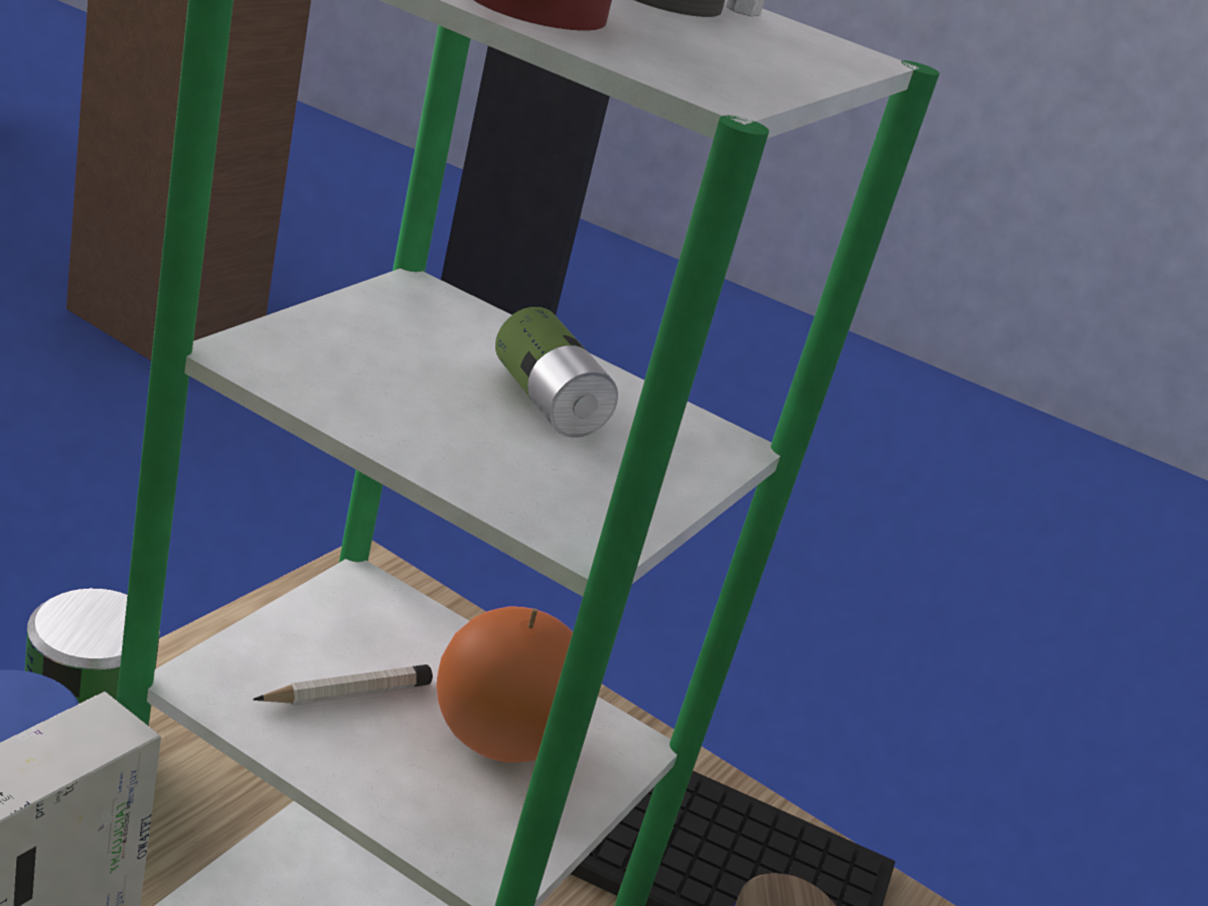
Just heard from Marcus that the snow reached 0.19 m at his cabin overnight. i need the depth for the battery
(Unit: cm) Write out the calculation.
Actual size ≈ 3.2 cm
Endpoints: (527, 394), (584, 348)
Apparent size = √((584 - 527)² + (394 - 348)²) = 73 px
Focal length ≈ 1490 px
Depth = focal length · actual size / apparent size = 1490 · 3.2 / 73 = 65.3 cm
